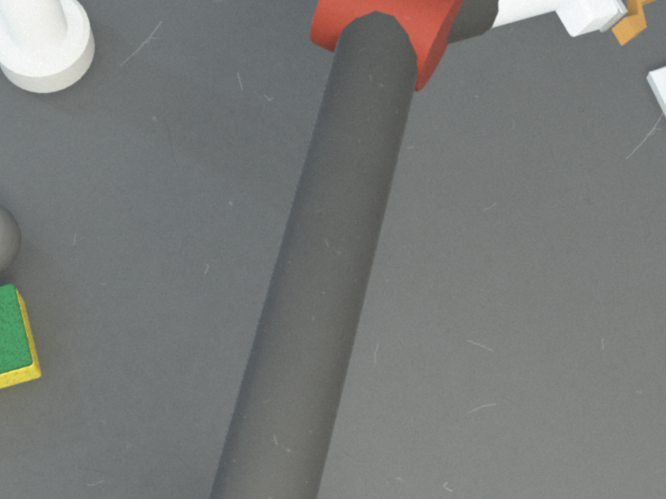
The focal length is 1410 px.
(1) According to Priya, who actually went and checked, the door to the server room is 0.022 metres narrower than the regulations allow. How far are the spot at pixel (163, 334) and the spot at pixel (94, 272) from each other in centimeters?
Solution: About 7 cm
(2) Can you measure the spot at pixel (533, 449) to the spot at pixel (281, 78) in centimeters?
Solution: About 33.4 cm
